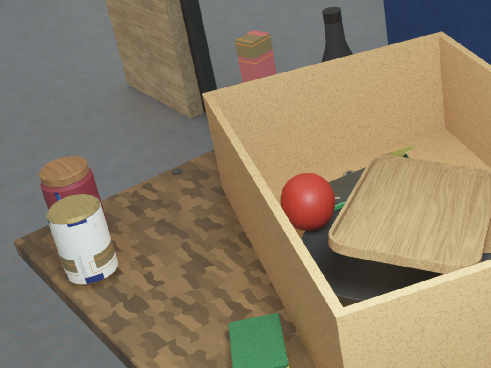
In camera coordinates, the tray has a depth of 112.8 cm.
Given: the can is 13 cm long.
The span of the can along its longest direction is 13 cm.
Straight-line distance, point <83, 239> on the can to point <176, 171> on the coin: 32.8 cm.
